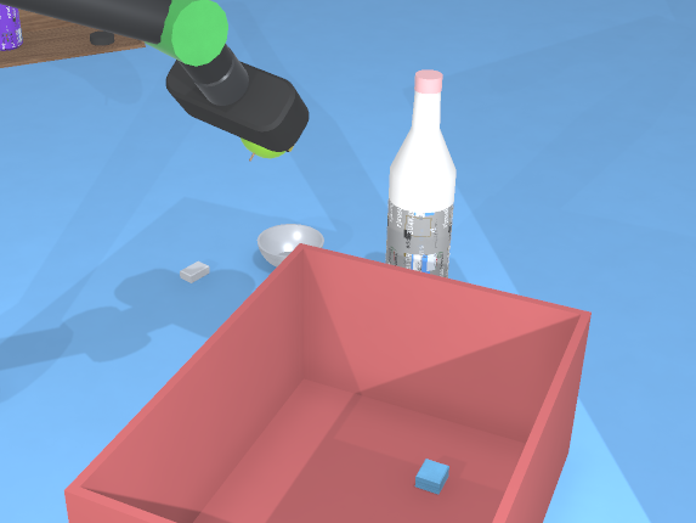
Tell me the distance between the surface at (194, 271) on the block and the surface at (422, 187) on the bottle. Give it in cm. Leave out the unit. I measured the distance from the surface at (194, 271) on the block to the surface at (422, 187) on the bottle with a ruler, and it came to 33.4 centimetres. 33.4
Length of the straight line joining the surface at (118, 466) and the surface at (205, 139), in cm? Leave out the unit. 96.5
